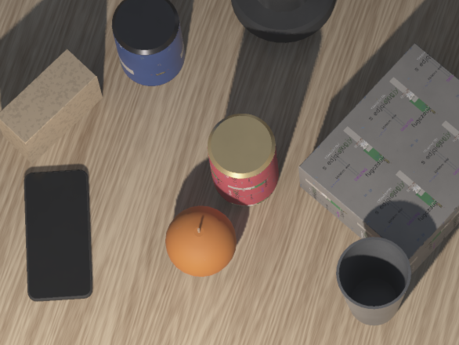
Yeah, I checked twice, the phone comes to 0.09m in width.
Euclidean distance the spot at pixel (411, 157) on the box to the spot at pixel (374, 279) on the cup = 0.18m
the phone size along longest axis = 0.19m
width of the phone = 0.09m
